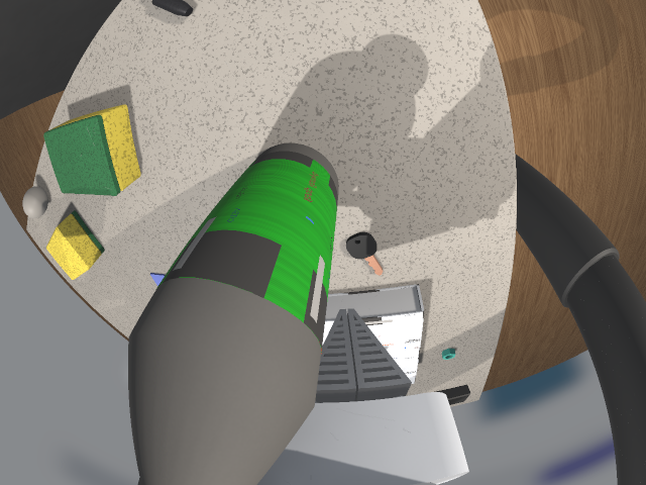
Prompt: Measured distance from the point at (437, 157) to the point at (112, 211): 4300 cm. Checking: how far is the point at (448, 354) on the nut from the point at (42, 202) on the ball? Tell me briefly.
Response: About 53.5 cm, straight-line.

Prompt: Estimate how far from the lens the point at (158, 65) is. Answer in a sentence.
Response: Its depth is about 10.4 cm.

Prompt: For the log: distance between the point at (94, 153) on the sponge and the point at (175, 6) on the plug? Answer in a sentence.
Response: My estimate is 10.4 cm.

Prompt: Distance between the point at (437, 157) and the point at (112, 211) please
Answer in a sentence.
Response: I think there's been a mix-up: it looks like 27.6 cm, not 4300 cm.

